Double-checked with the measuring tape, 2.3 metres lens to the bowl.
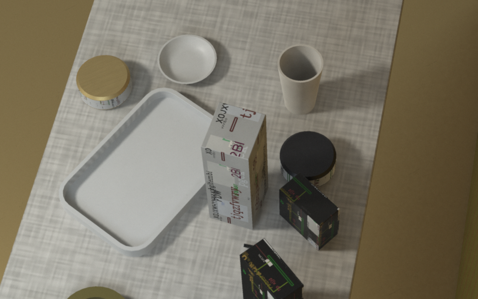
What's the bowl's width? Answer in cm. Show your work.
Distance from the camera ≈ 230.0 cm (as stated)
Edges: (157, 59), (216, 59)
Size in the image = 216 − 157 = 59 px
Focal length ≈ 1240 px
Physical size = distance from the camera × size in the image / focal length = 230.0 × 59 / 1240 = 10.9 cm
